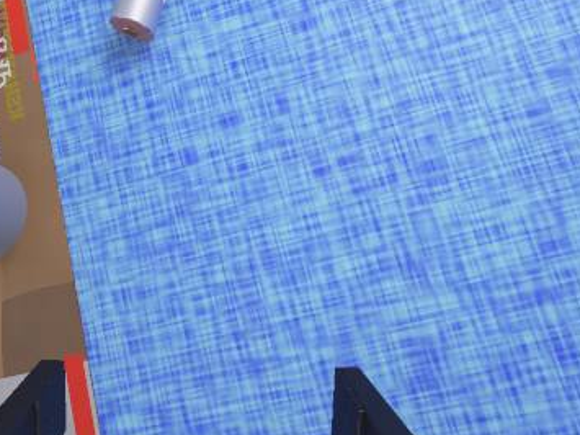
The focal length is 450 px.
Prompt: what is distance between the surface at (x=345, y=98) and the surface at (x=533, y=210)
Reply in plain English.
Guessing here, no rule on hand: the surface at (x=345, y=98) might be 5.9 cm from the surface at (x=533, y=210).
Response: As the crow flies, the surface at (x=345, y=98) to the surface at (x=533, y=210) is 7.3 cm.

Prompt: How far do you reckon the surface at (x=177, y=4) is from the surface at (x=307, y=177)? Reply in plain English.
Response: Measured in 3D, the distance from the surface at (x=177, y=4) to the surface at (x=307, y=177) is 8.9 cm.

